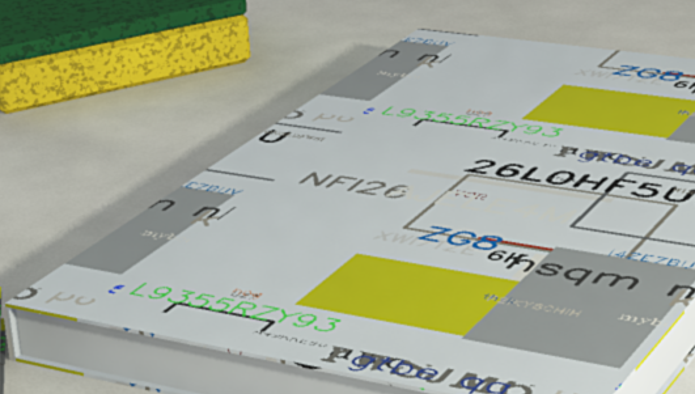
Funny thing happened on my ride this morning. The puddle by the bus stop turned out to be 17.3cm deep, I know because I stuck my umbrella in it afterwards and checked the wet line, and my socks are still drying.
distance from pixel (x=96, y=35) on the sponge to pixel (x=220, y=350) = 23.6cm
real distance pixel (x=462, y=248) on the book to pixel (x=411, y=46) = 16.6cm
